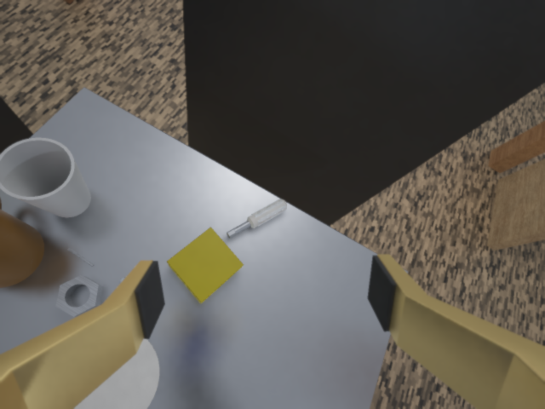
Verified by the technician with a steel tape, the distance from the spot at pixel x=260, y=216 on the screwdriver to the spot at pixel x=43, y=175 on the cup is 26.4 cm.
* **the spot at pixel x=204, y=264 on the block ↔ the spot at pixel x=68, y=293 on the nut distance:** 15.2 cm
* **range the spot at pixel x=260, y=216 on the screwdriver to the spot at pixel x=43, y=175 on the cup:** 26.4 cm
